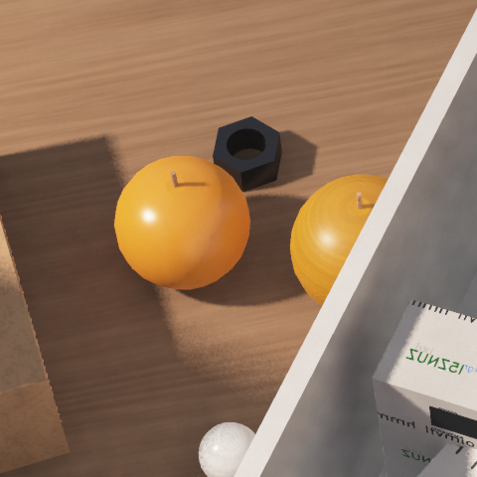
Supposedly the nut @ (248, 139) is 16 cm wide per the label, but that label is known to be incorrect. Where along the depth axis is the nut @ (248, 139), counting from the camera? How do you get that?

Real size ≈ 3.4 cm
Opposite edges: (217, 164), (280, 142)
Size in pixels = √((280 - 217)² + (164 - 142)²) = 67 px
Focal length ≈ 2230 px
Distance = focal length · real size / size in pixels = 2230 · 3.4 / 67 = 113.2 cm
